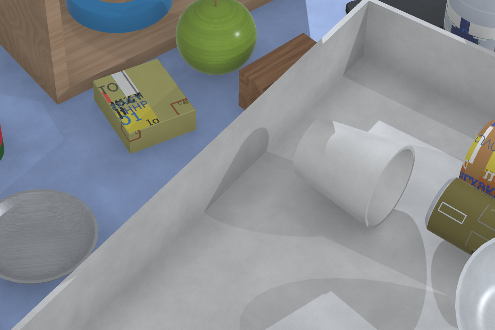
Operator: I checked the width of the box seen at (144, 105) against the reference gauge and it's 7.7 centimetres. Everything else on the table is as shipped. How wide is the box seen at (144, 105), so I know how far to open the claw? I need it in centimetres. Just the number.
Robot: 7.7
